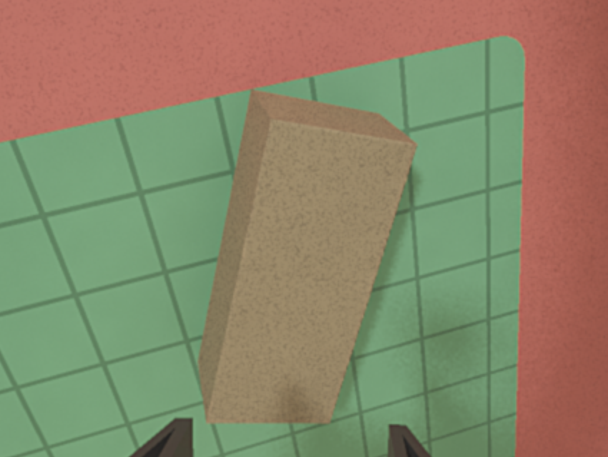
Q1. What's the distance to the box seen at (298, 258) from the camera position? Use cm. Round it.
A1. 24

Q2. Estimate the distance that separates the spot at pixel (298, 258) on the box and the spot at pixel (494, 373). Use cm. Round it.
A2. 18

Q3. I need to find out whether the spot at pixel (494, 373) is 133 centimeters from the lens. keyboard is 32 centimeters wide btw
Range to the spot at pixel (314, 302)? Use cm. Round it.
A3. 25

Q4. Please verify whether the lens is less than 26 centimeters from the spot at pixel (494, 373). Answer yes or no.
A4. No

